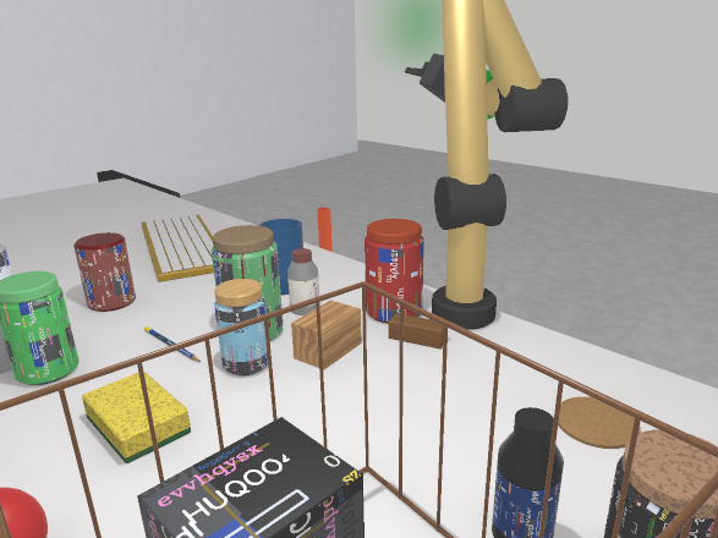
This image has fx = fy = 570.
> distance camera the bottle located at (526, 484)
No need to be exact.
Approx. 17 inches
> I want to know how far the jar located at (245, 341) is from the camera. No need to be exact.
Approx. 28 inches
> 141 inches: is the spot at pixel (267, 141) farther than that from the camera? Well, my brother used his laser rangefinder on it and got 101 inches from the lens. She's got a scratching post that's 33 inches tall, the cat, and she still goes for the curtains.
No
